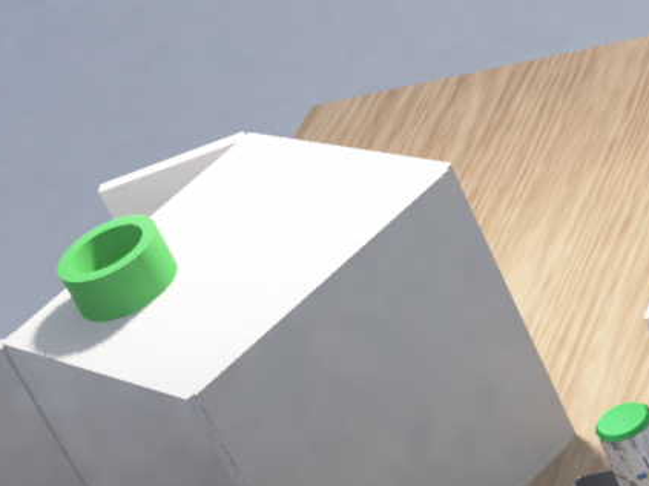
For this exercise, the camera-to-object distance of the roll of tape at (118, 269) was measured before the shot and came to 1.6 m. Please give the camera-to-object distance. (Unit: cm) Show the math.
Depth = 160.0 cm (from the question)
No estimate is needed, so the answer is 160.0 cm.
